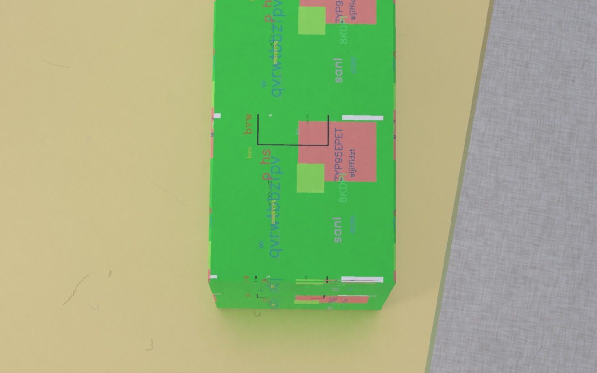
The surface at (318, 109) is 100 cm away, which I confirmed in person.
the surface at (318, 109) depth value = 100 cm
